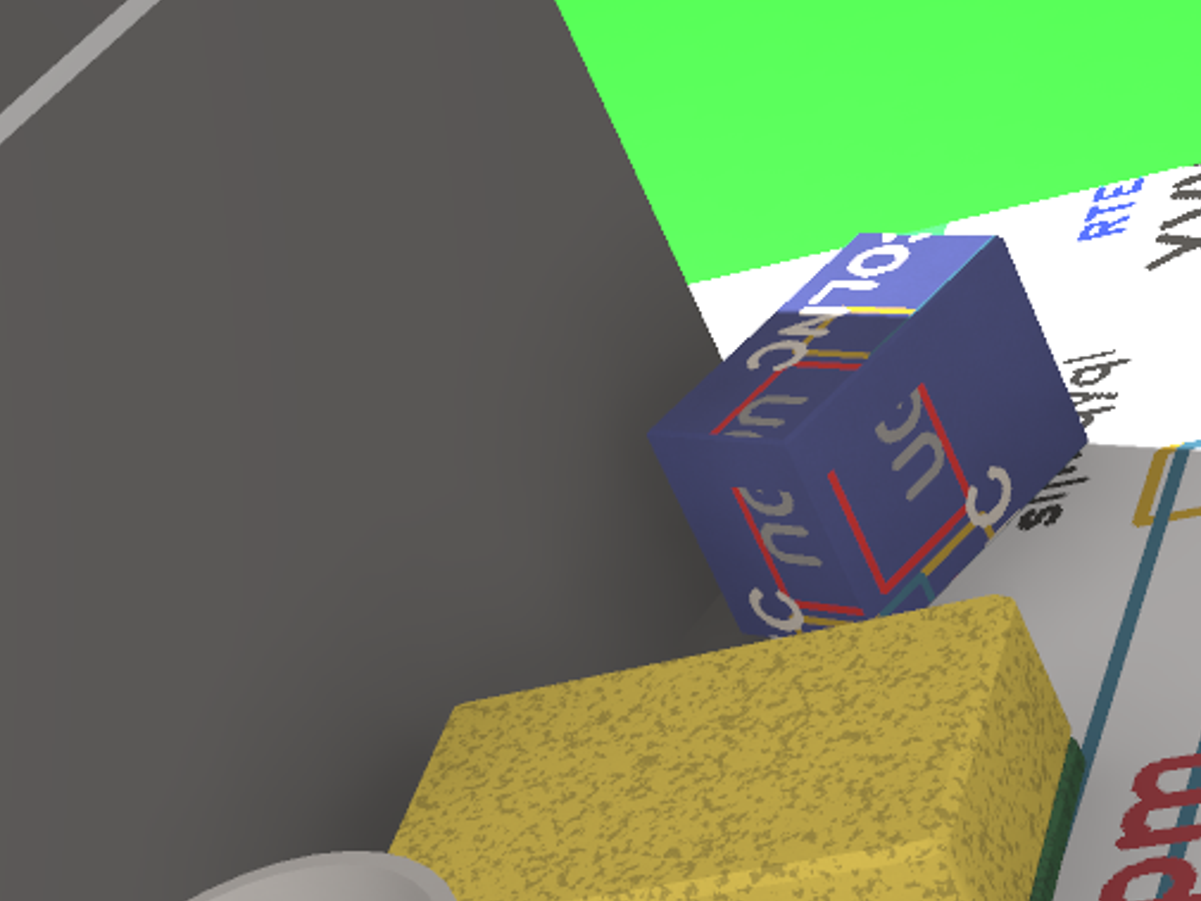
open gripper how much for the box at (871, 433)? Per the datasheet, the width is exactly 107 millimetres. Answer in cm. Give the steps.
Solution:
Actual span = 10.7 cm (from the question)
No estimate is needed, so the answer is 10.7 cm.
